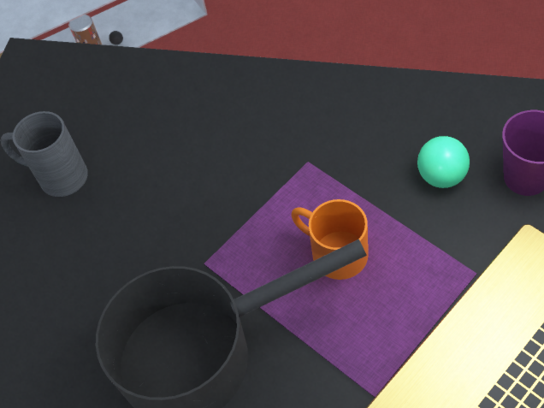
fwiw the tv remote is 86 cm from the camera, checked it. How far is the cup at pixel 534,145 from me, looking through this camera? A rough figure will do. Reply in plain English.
114 cm or so.
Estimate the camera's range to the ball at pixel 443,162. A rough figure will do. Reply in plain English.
That's 110 cm.
